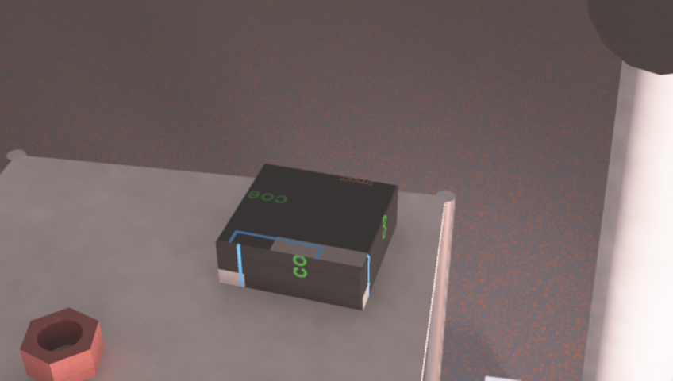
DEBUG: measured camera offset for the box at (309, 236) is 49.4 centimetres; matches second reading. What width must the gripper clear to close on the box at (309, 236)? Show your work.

Distance: about 49.4 cm (given)
Endpoints: (230, 218), (386, 249)
Apparent span = sqrt((386 - 230)^2 + (249 - 218)^2) = 159 px
Focal length: about 950 px
True span = distance * apparent span / focal length = 49.4 * 159 / 950 = 8.3 cm
